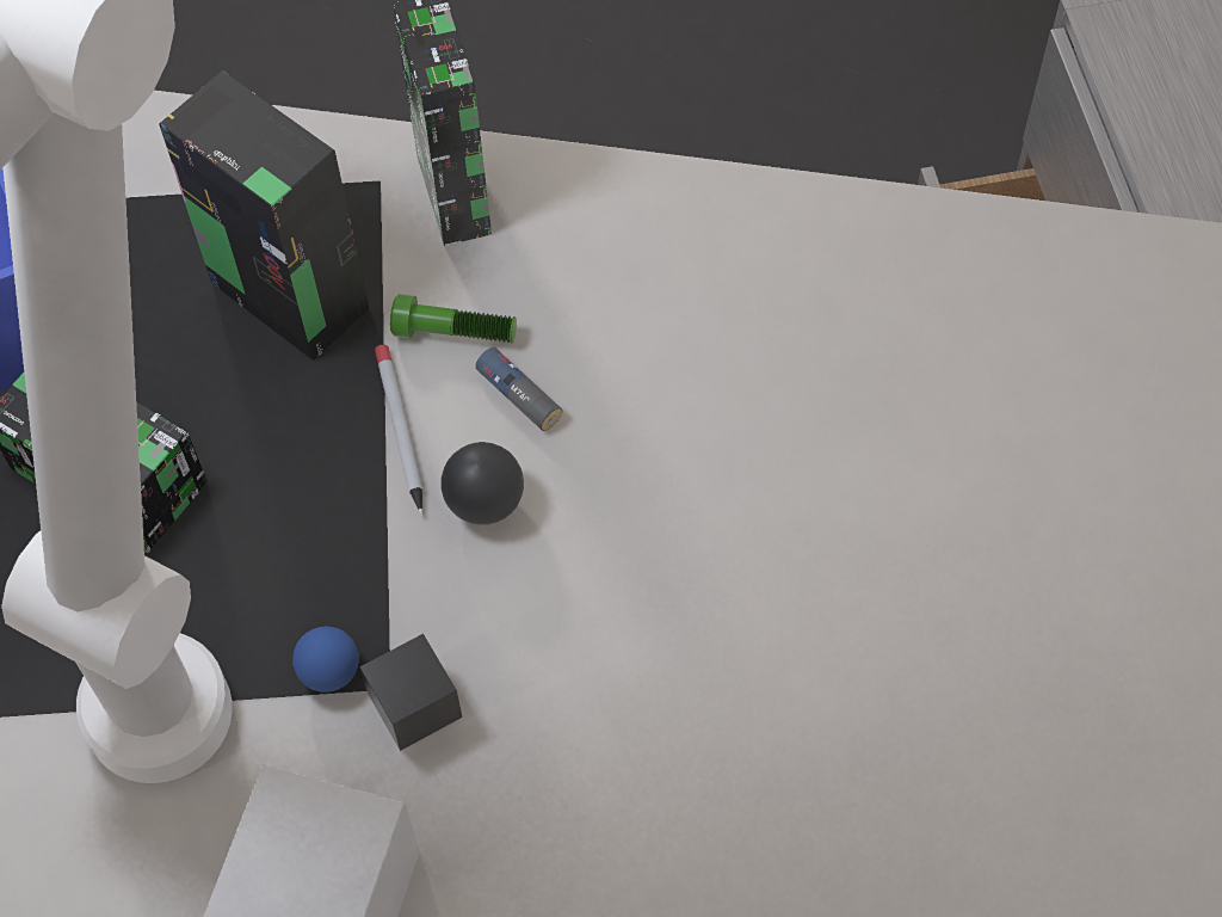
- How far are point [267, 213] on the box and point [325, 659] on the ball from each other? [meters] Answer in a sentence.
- From point [267, 213] on the box to point [325, 659] on the ball it is 0.3 metres.
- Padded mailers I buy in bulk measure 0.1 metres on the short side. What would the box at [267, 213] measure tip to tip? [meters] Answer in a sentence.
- Along its longest axis, the box at [267, 213] measures 0.2 metres.
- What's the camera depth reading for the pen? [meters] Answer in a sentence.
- Measured from the camera, the pen is 1.4 metres away.
